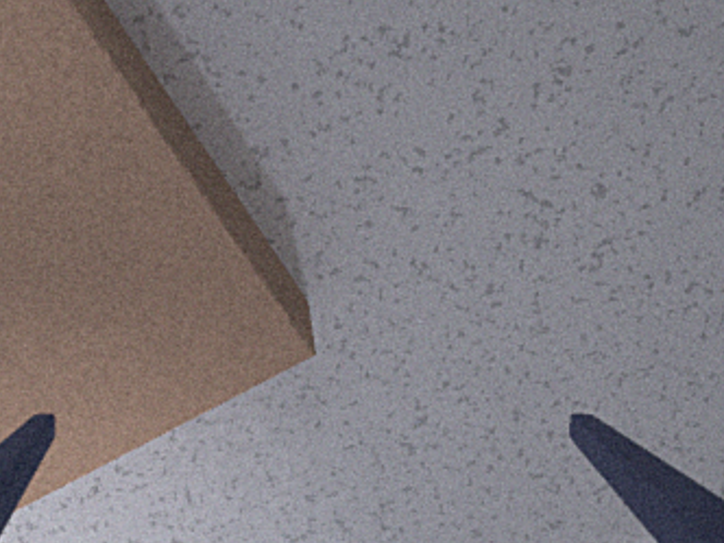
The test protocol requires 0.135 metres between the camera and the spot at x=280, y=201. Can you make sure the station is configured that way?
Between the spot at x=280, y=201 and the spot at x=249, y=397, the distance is 0.092 metres.
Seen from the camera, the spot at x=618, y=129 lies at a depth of 0.253 metres.
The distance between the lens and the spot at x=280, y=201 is 0.245 metres.
